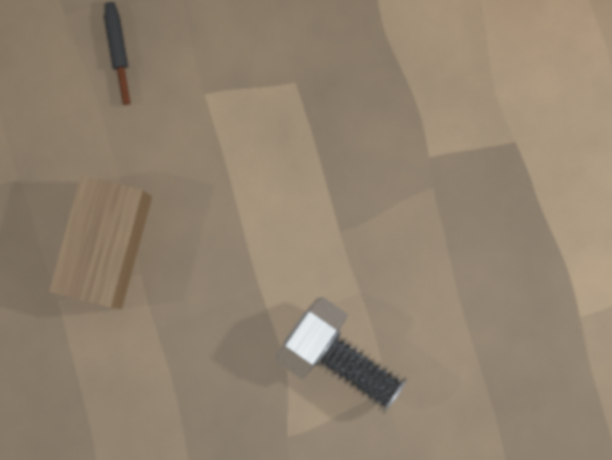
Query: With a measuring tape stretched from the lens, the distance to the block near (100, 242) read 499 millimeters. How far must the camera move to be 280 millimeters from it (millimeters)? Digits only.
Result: 219
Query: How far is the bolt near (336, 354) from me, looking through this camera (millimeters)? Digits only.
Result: 494
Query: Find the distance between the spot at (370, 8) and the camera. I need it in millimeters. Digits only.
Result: 523
